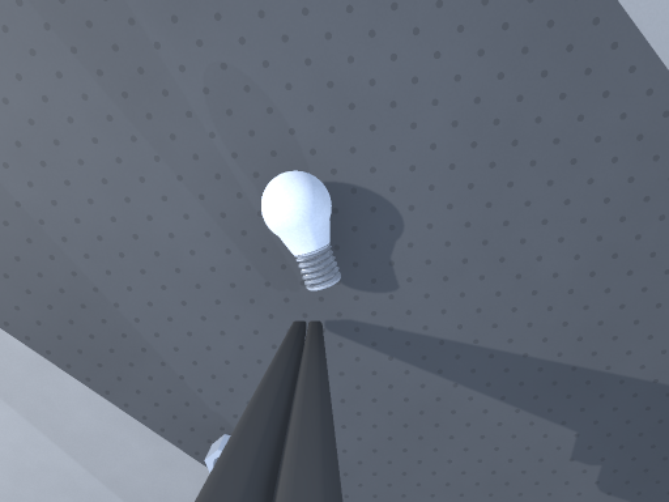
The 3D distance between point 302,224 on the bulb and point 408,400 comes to 9.9 cm.
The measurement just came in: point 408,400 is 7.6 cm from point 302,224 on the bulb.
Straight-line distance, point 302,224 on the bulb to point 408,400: 7.6 cm.
